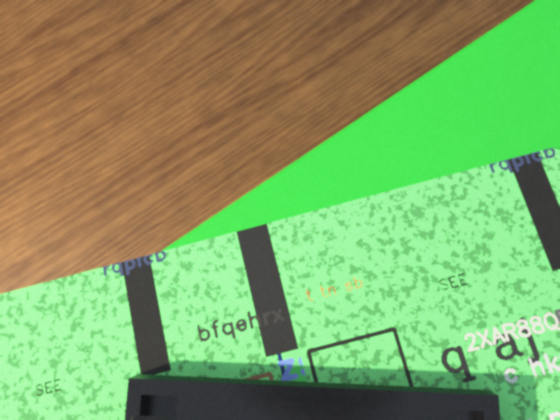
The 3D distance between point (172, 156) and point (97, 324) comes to 0.862 m.
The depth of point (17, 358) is 0.232 m.
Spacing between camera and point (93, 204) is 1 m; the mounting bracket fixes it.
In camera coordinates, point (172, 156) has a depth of 1.01 m.
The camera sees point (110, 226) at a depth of 0.986 m.
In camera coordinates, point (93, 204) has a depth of 1 m.
